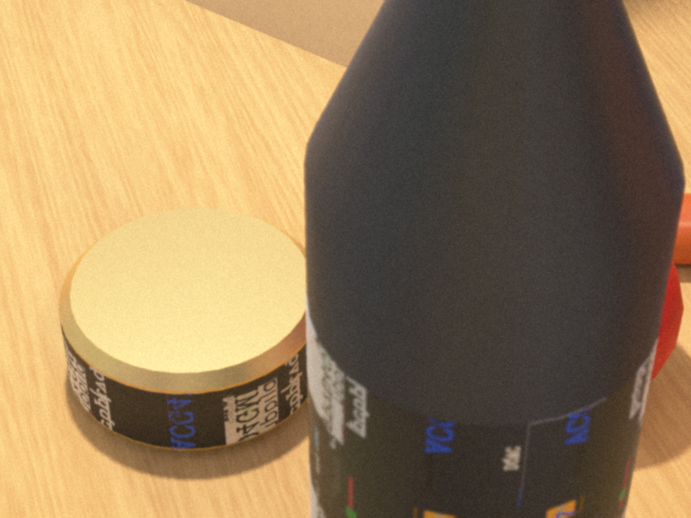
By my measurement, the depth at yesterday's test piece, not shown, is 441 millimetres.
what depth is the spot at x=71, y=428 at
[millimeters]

522 millimetres.

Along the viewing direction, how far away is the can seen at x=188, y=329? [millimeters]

506 millimetres.

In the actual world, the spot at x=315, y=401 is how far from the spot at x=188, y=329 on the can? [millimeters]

156 millimetres.

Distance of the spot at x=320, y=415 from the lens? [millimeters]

355 millimetres.

